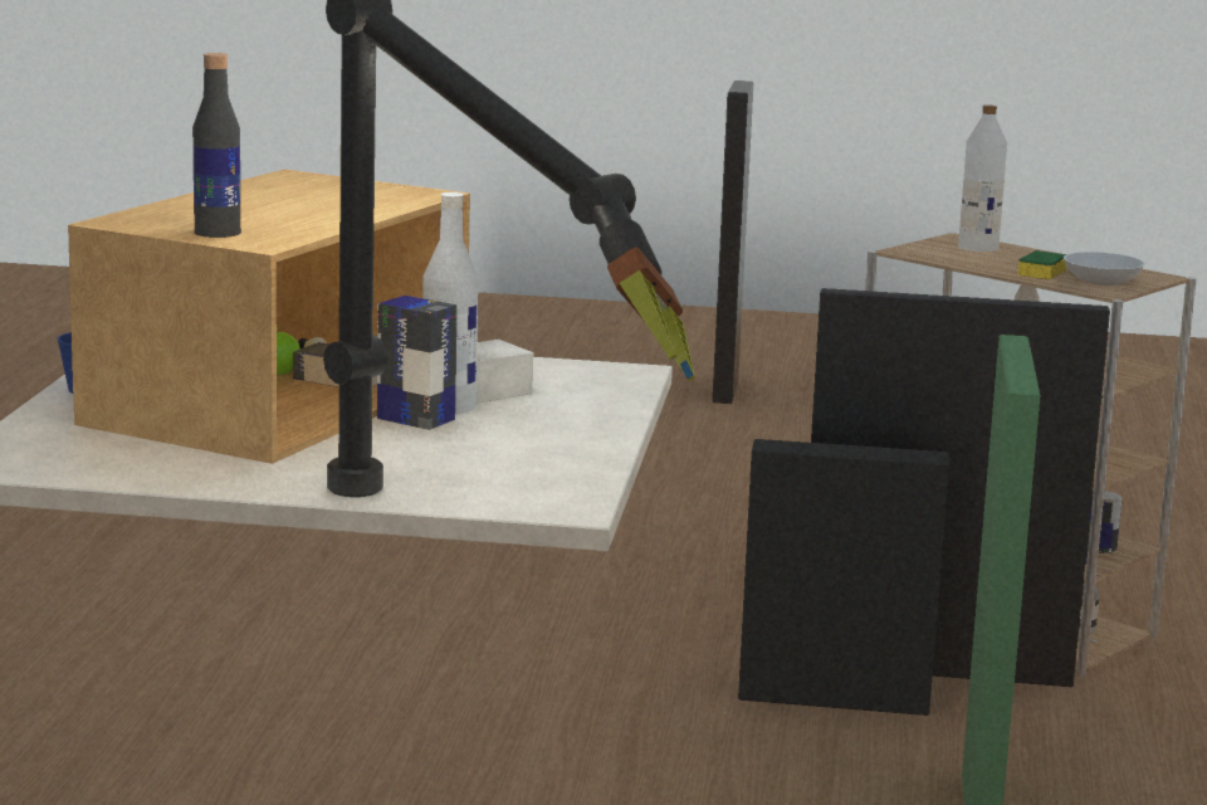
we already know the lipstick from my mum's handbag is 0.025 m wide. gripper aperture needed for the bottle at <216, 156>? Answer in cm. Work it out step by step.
Distance: about 289.7 cm
Opposite edges: (192, 145), (239, 144)
Size in pixels = sqrt((239 - 192)^2 + (145 - 144)^2) = 47 px
Focal length: about 2270 px
Physical size = distance * size in pixels / focal length = 289.7 * 47 / 2270 = 6.0 cm
